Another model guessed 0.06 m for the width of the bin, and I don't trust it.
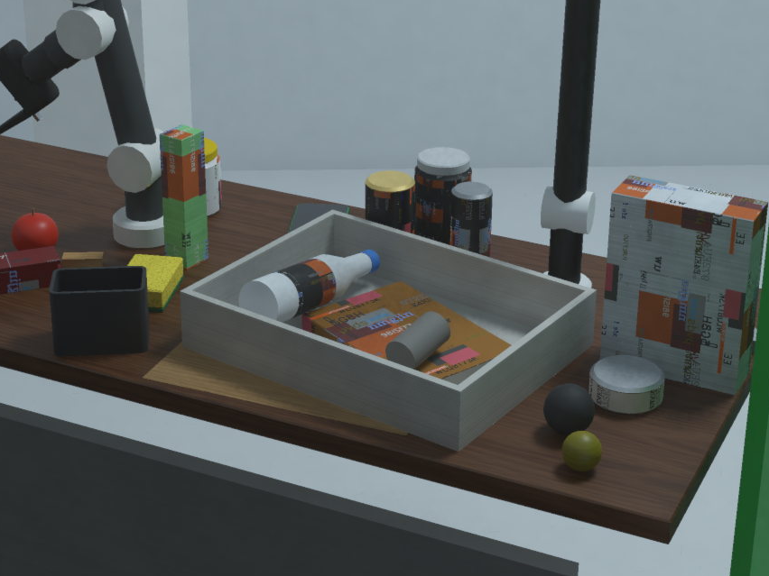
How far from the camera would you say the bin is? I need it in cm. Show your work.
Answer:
True span: about 11.4 cm
Edges: (50, 312), (148, 308)
Apparent span = sqrt((148 - 50)^2 + (312 - 308)^2) = 98 px
Focal length: about 1630 px
Distance = focal length * true span / apparent span = 1630 * 11.4 / 98 = 189.6 cm
